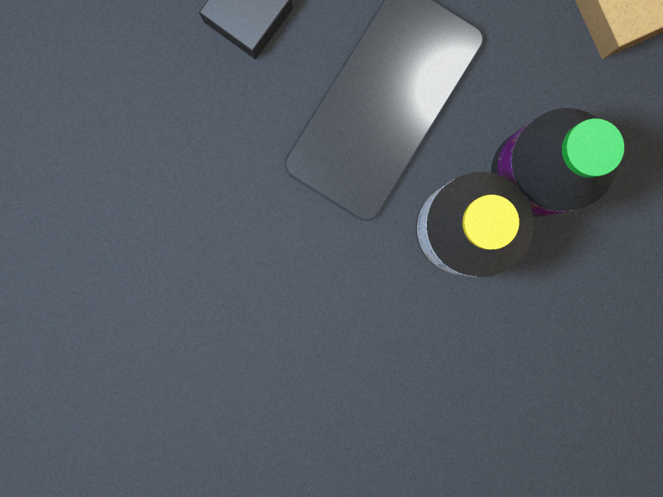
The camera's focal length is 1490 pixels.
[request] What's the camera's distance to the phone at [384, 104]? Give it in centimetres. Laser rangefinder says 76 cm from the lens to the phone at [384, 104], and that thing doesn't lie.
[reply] 76 cm
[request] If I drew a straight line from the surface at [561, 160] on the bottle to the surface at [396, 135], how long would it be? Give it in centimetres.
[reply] Approx. 16.3 cm
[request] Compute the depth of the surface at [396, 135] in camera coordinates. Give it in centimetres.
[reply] Approx. 76 cm
